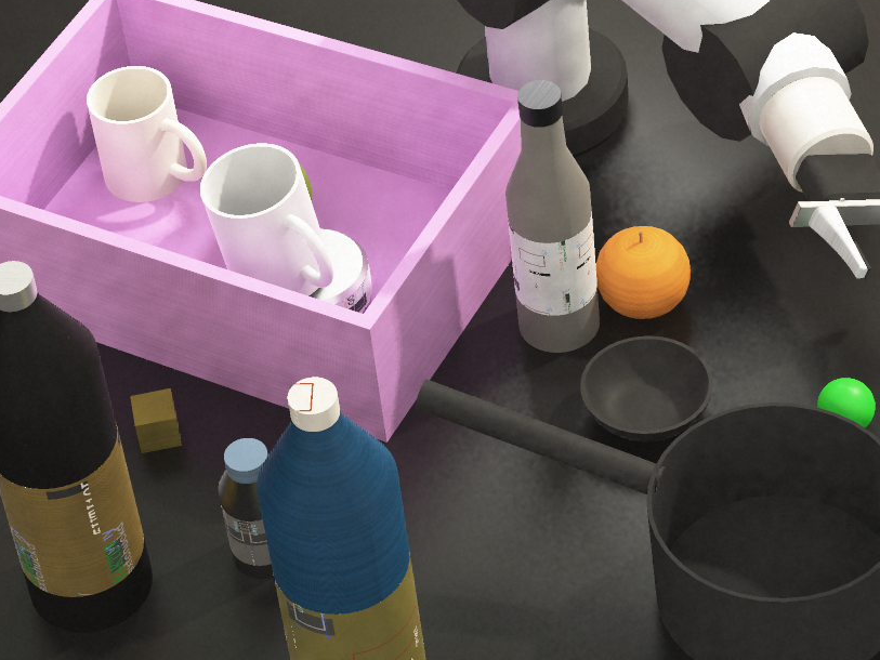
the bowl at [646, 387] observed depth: 2.19 metres.
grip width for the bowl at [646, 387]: 0.09 metres.
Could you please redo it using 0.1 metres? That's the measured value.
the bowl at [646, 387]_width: 0.1 metres.
